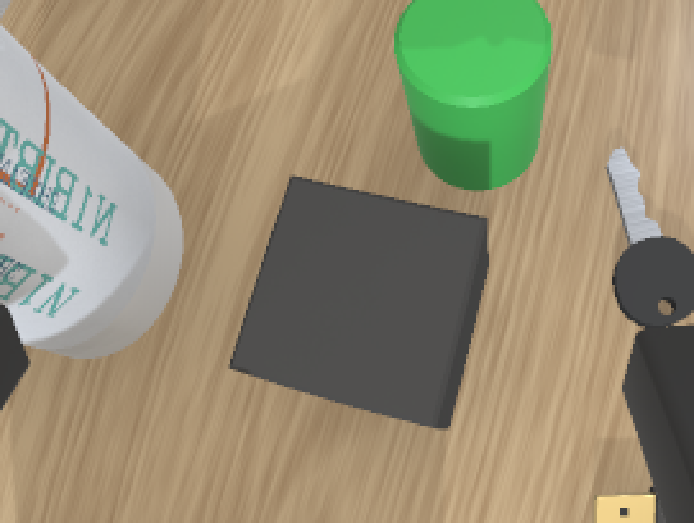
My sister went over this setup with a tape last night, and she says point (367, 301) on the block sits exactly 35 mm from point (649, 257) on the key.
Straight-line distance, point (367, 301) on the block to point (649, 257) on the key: 35 mm.
